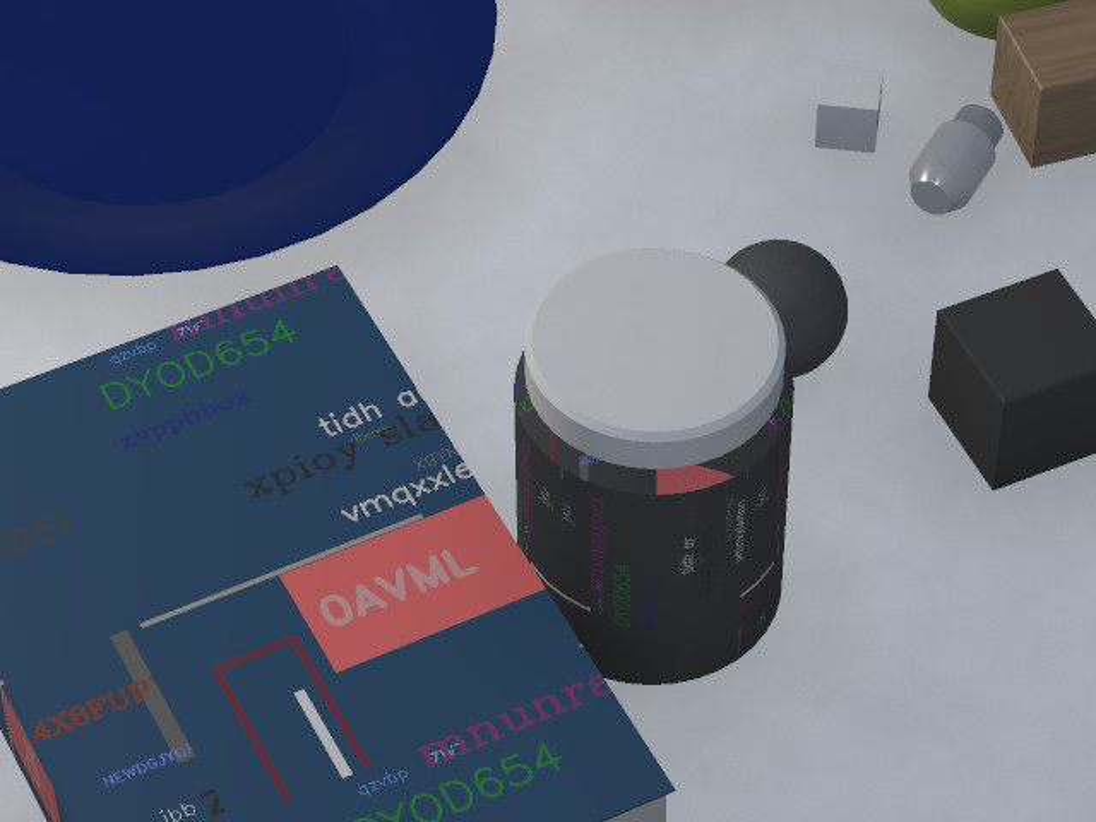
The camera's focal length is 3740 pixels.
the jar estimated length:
0.126 meters
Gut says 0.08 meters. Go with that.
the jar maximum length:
0.126 meters
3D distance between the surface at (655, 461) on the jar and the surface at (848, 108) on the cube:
0.242 meters
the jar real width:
0.075 meters
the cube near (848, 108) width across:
0.02 meters
